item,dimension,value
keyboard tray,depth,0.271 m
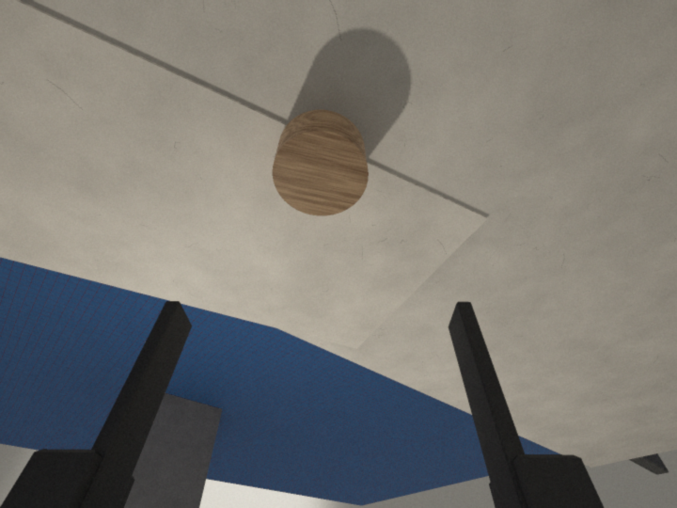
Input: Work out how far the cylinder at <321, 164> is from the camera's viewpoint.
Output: Around 0.192 m.
